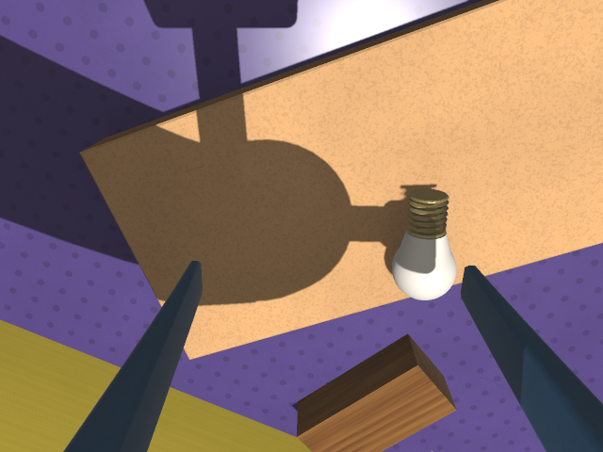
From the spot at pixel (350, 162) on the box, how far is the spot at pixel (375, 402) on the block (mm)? 116 mm
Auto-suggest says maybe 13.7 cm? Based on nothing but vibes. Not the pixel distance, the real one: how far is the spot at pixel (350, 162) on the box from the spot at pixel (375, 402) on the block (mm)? 116 mm
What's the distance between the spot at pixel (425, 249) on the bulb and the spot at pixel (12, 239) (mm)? 183 mm
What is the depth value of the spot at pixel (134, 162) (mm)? 178 mm
